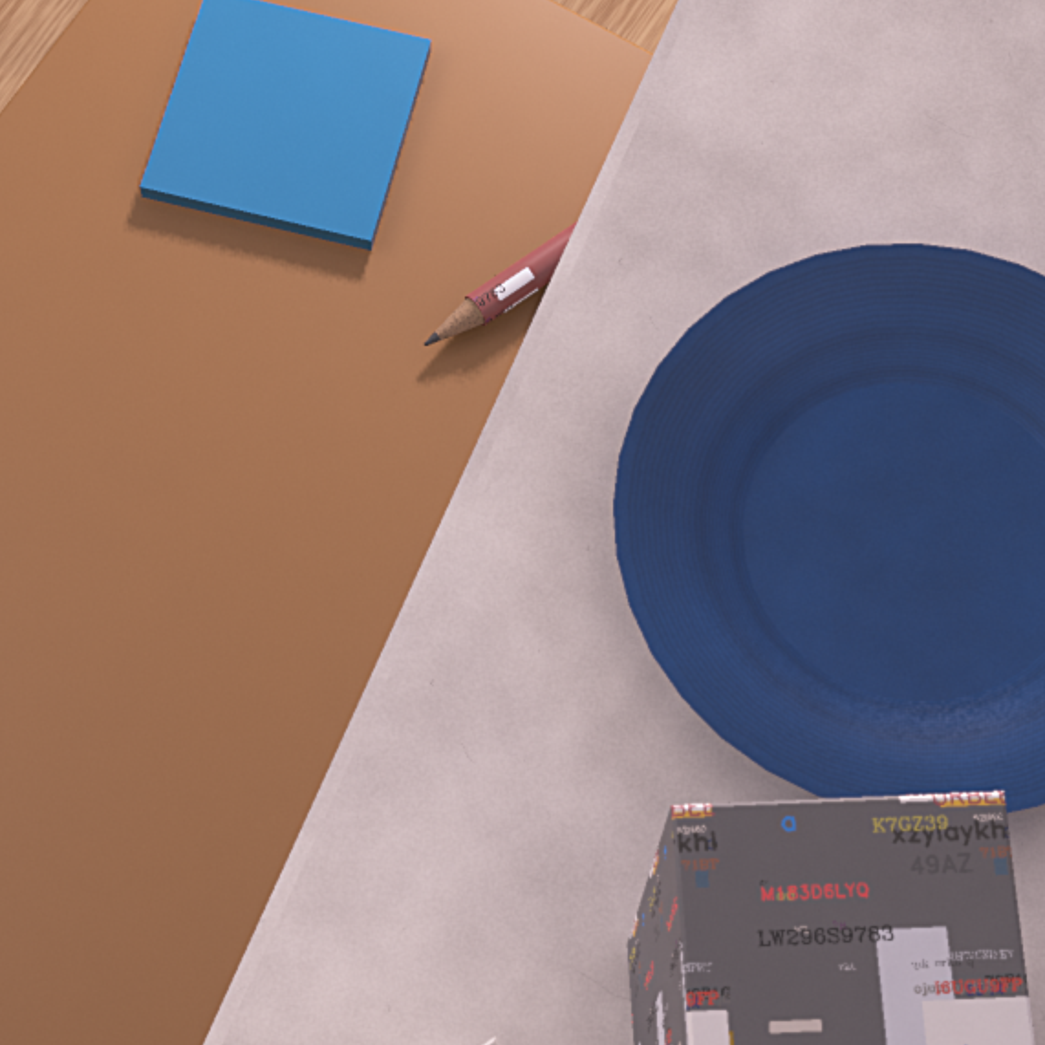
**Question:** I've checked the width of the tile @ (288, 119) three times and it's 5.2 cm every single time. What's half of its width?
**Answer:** 2.6 cm.

